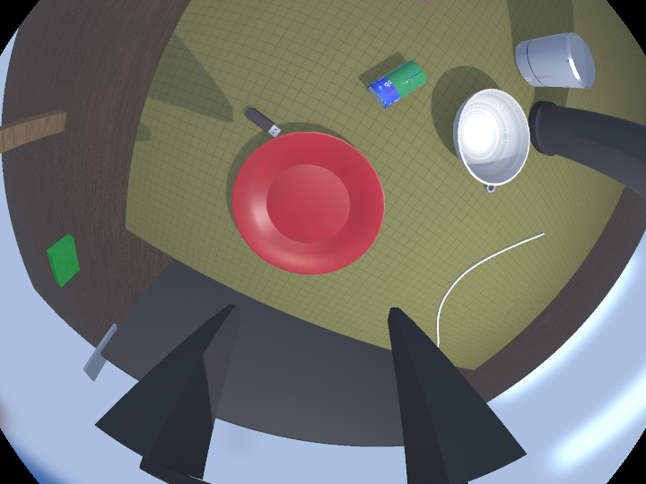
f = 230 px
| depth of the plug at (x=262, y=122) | 246 mm |
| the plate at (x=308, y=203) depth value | 302 mm |
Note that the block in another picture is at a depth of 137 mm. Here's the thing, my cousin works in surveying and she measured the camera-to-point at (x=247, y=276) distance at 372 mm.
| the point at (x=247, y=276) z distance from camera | 372 mm |
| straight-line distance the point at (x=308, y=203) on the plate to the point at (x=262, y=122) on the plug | 120 mm |
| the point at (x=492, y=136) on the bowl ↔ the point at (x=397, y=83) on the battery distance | 162 mm |
